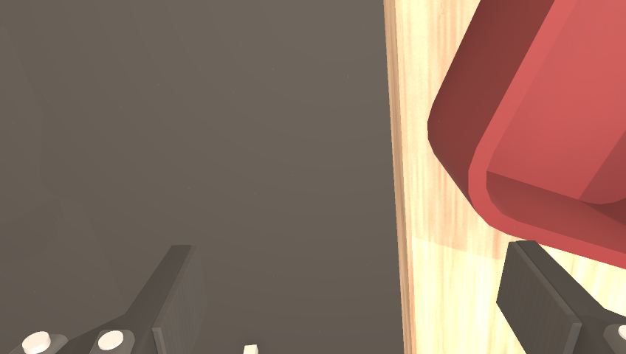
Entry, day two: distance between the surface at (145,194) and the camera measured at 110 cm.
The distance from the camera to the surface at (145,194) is 110 cm.
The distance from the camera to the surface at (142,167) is 107 cm.
